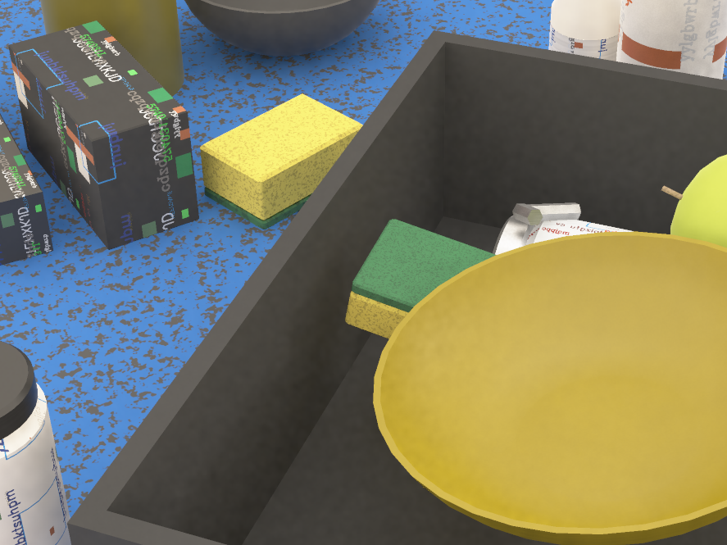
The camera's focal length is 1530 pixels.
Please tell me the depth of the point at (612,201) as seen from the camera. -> 864 millimeters
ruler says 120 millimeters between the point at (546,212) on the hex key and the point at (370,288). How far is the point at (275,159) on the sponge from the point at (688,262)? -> 298 millimeters
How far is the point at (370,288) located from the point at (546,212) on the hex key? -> 120 millimeters
